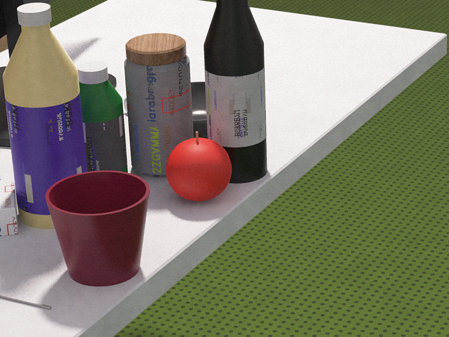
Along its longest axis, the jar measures 14.7 cm.
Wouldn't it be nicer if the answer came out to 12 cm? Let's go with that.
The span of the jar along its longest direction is 14.7 cm.
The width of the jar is 6.5 cm.
